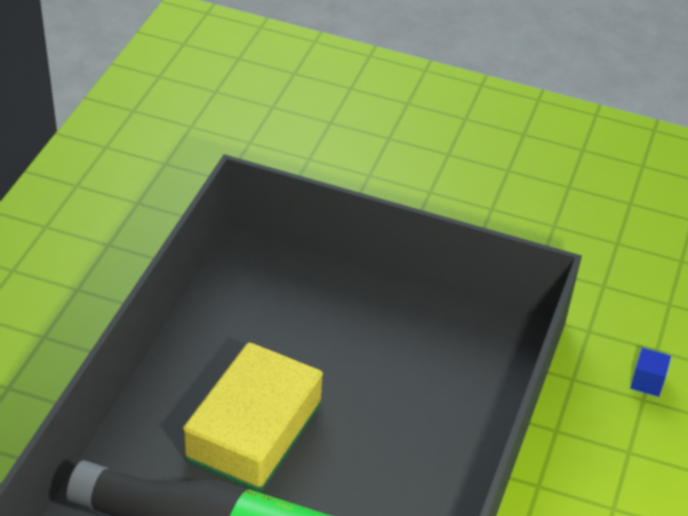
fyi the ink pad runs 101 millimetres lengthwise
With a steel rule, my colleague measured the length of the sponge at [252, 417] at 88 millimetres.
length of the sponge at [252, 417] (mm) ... 88
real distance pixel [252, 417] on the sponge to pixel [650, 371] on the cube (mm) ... 269
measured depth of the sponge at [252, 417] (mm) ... 855
